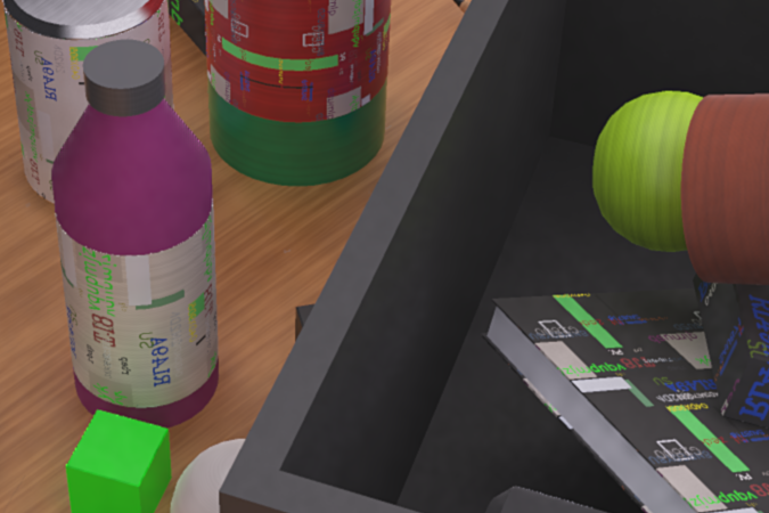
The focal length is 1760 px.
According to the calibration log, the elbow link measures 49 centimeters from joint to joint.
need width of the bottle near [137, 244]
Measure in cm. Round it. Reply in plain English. Edge to edge, the bottle near [137, 244] spans 6 centimeters.
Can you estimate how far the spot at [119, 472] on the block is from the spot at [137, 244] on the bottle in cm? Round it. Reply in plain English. Straight-line distance, the spot at [137, 244] on the bottle to the spot at [119, 472] on the block: 9 centimeters.
